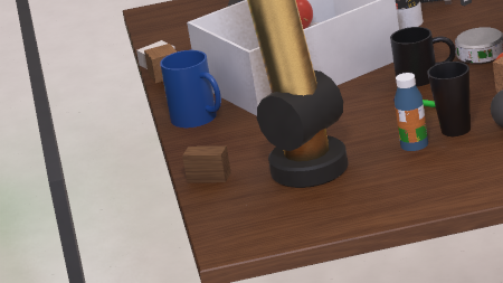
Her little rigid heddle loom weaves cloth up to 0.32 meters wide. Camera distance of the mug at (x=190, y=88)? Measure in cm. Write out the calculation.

True size ≈ 9.2 cm
Endpoints: (165, 93), (216, 83)
Size in the image = √((216 - 165)² + (93 - 83)²) = 52 px
Focal length ≈ 2350 px
Depth = focal length · true size / size in the image = 2350 · 9.2 / 52 = 415.8 cm
